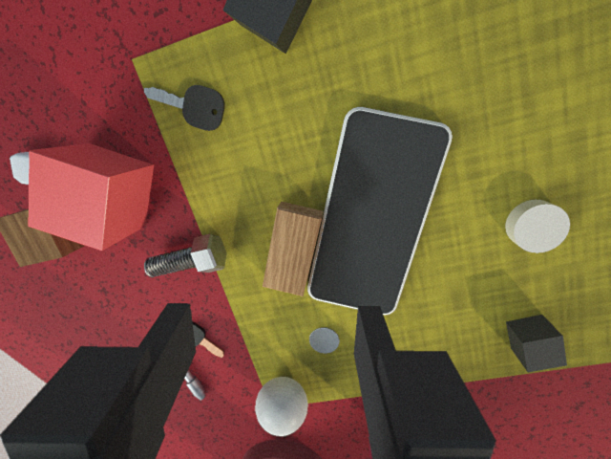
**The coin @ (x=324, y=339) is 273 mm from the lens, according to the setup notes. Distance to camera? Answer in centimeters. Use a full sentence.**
The z-distance from the camera to the coin @ (x=324, y=339) is 27.3 cm.

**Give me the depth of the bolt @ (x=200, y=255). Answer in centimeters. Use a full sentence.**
The distance from the camera to the bolt @ (x=200, y=255) is 23.4 cm.

